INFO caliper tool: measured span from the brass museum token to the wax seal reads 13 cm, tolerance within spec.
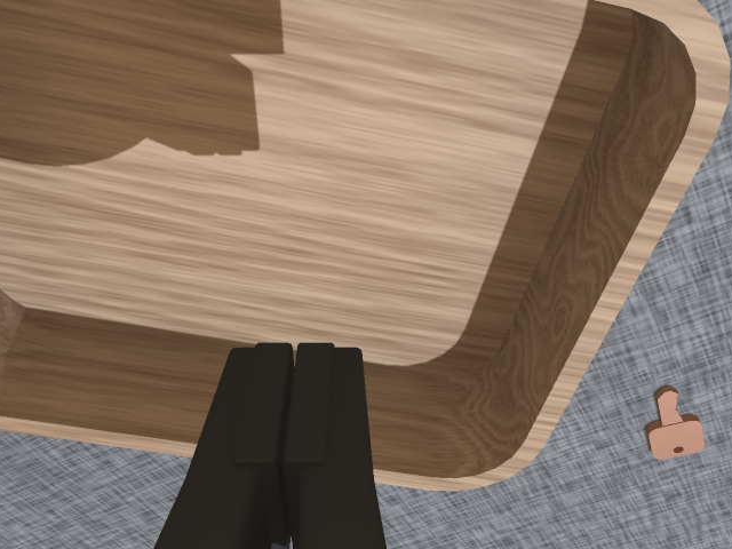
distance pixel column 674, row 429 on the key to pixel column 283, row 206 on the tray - 17.6 cm
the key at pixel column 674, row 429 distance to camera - 26.9 cm
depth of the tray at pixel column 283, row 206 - 21.2 cm
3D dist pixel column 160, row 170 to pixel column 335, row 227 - 5.5 cm
